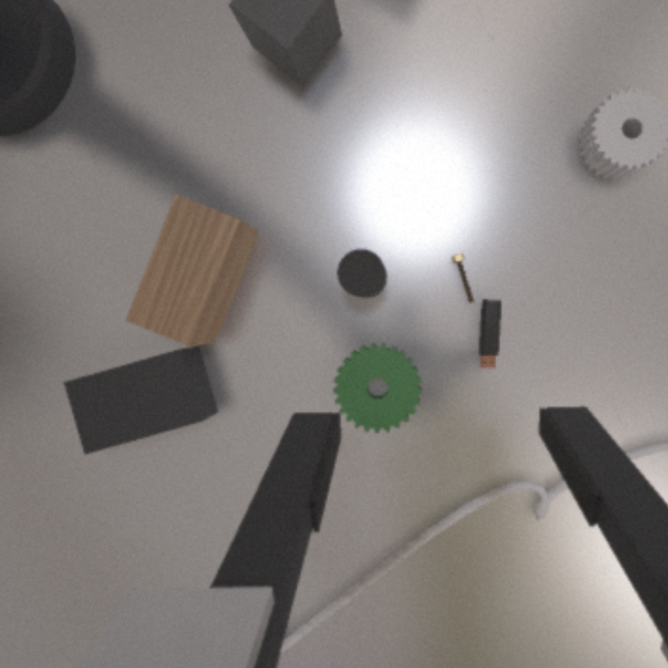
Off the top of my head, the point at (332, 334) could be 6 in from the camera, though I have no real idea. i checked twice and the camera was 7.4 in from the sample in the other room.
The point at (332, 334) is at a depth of 10 in.
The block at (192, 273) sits 9 in from the camera.
